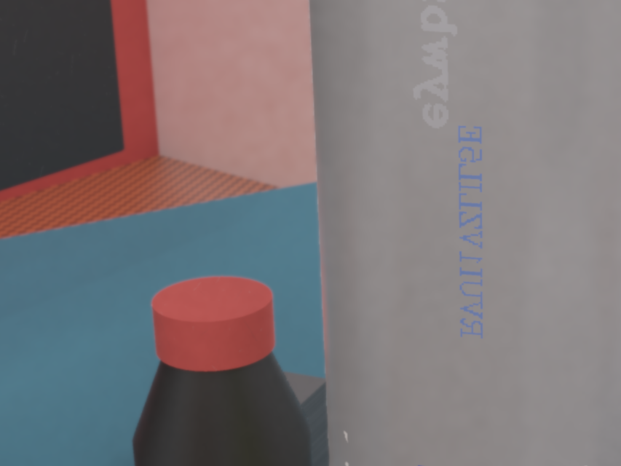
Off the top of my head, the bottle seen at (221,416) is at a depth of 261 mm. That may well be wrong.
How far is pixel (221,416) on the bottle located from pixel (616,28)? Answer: Around 170 mm.
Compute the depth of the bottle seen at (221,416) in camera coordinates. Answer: Around 360 mm.
